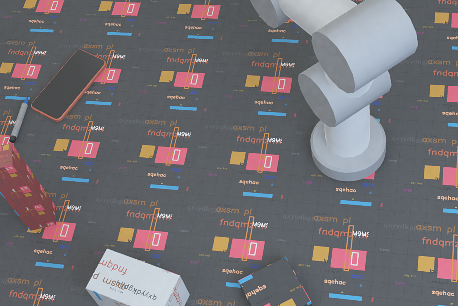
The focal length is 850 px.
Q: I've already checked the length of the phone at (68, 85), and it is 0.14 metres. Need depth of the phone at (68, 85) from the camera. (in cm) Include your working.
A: Real span ≈ 14.0 cm (as stated)
Edges: (43, 115), (93, 55)
Apparent span = sqrt((93 - 43)^2 + (115 - 55)^2) = 78 px
Distance = focal length * real span / apparent span = 850 * 14.0 / 78 = 152.6 cm
